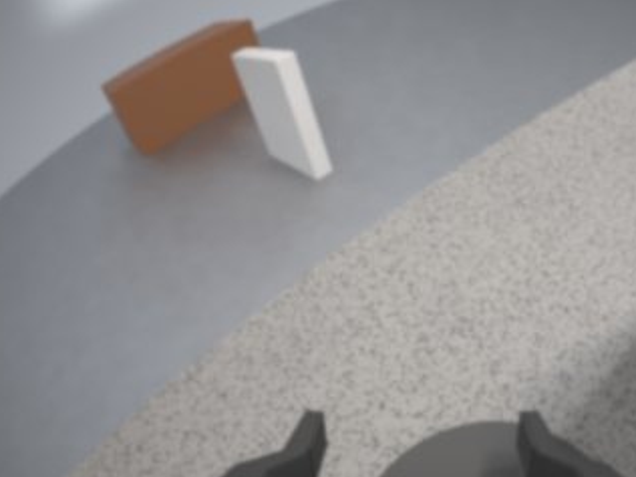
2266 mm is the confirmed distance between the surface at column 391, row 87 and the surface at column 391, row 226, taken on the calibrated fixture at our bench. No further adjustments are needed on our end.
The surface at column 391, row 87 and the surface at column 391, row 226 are 2266 mm apart.
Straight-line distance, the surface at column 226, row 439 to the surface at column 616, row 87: 447 mm.
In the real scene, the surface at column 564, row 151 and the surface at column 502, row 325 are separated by 171 mm, point to point.
